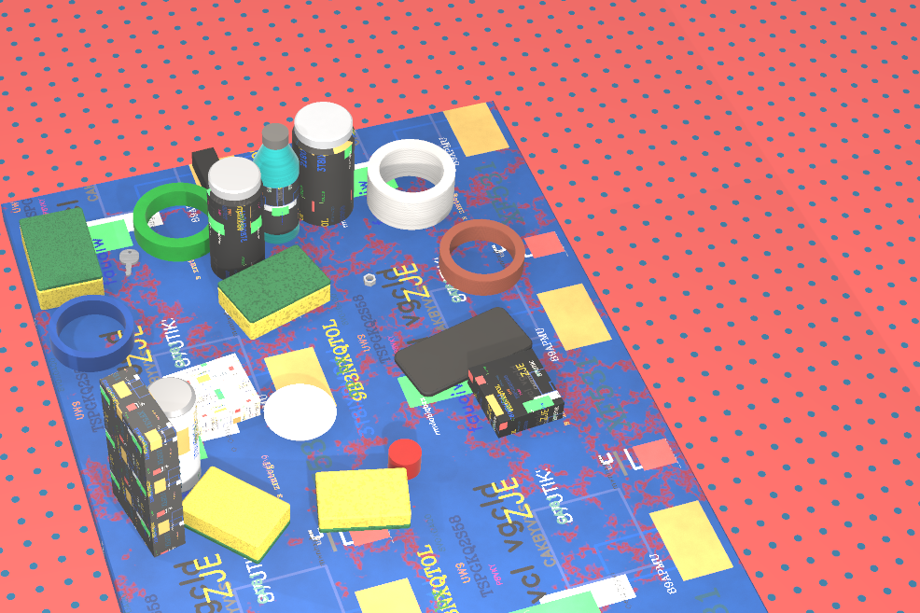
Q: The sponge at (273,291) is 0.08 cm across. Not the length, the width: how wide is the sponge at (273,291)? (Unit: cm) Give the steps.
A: 0.08 cm can't be right, so I'll go by the picture.
Depth: about 230.7 cm
Endpoints: (260, 262), (288, 320)
Span in the image = sqrt((288 - 260)^2 + (320 - 262)^2) = 64 px
Focal length: about 2060 px
Real span = depth * span in the image / focal length = 230.7 * 64 / 2060 = 7.2 cm
